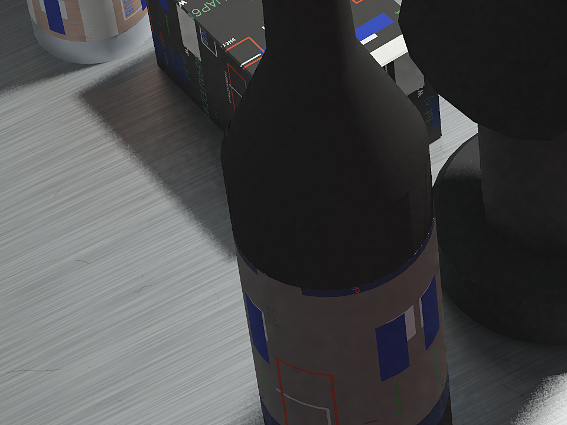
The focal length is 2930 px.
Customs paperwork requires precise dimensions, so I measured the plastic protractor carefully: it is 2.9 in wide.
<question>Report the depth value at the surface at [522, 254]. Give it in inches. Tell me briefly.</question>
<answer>48 in from the camera.</answer>
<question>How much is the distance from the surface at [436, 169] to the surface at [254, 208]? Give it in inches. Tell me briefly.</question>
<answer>Just about 10 in.</answer>
